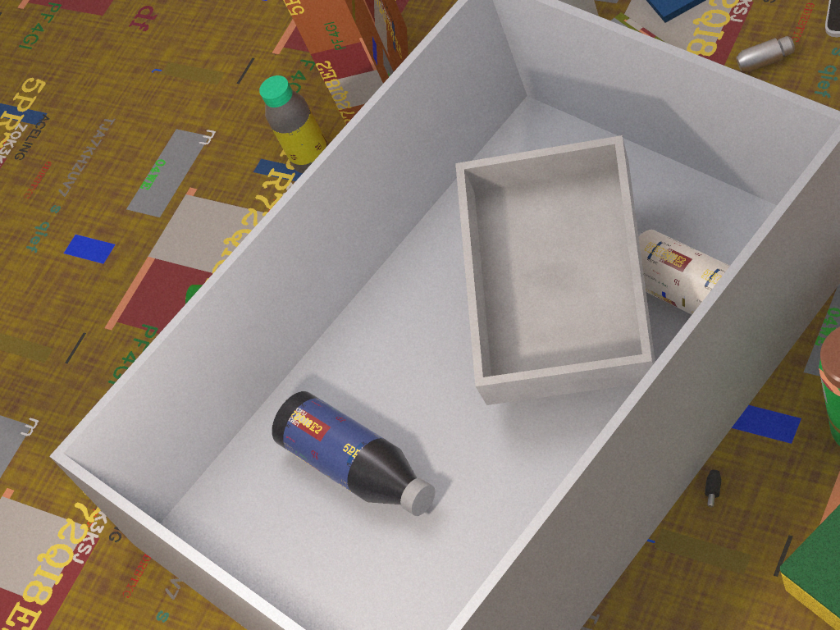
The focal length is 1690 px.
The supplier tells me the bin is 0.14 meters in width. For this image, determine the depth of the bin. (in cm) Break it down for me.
Actual size ≈ 14.0 cm (your figure)
Opposite edges: (466, 282), (641, 258)
Size in the image = √((641 - 466)² + (282 - 258)²) = 177 px
Depth = focal length · actual size / size in the image = 1690 · 14.0 / 177 = 133.7 cm
